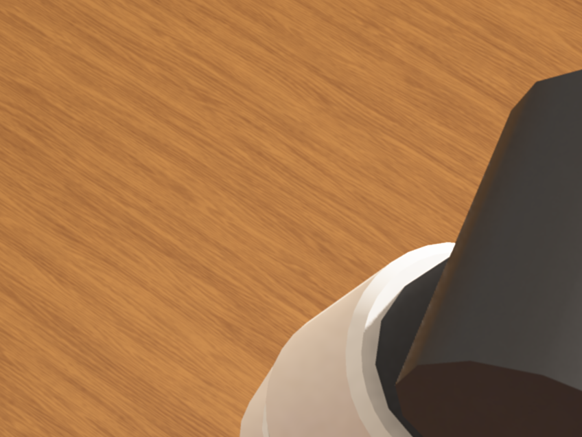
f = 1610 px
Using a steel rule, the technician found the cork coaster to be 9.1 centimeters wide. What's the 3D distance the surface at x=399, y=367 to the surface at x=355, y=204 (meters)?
1.423
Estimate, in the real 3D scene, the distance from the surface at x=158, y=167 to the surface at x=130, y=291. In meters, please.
0.156
